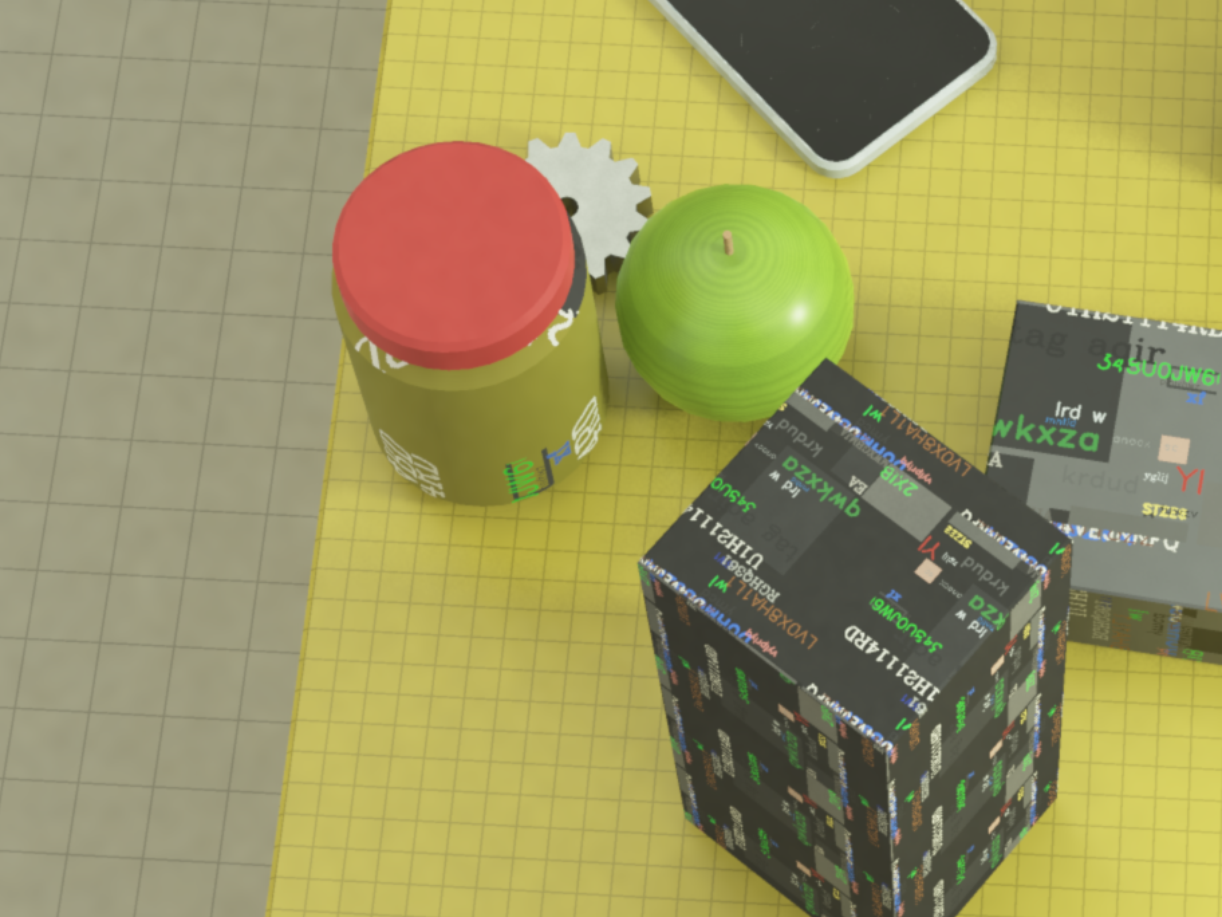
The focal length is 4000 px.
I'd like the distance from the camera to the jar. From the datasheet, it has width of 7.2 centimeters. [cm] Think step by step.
Actual size ≈ 7.2 cm (as stated)
Edges: (349, 354), (592, 293)
Size in the image = √((592 - 349)² + (354 - 293)²) = 251 px
Depth = focal length · actual size / size in the image = 4000 · 7.2 / 251 = 114.7 cm
